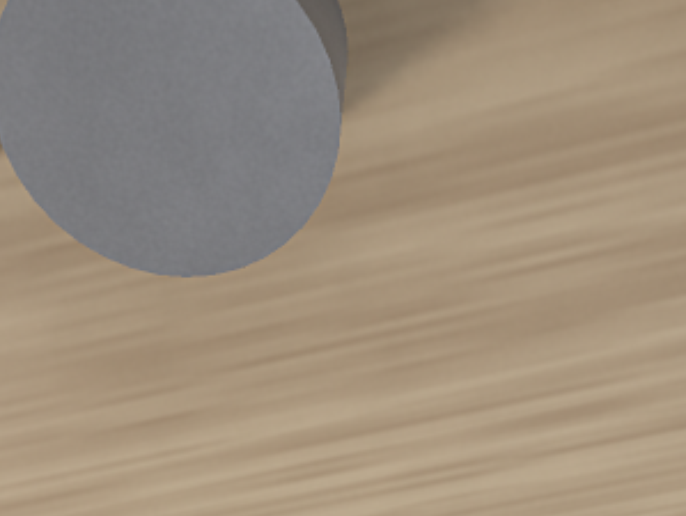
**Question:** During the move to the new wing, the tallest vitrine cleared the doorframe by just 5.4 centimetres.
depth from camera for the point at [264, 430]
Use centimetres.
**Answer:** Around 17.8 centimeters.

